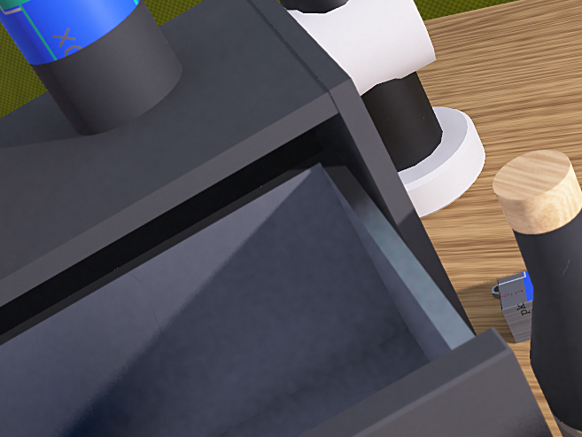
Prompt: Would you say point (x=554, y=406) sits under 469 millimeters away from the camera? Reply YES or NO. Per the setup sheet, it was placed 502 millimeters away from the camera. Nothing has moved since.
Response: NO

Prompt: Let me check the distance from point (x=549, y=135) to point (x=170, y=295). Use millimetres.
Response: About 557 millimeters

